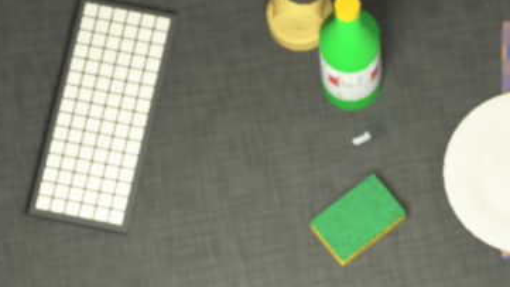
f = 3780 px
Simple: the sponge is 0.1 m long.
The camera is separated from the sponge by 4.6 m.
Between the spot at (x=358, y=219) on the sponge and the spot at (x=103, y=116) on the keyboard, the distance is 0.3 m.
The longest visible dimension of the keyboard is 0.3 m.
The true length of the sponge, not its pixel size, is 0.1 m.
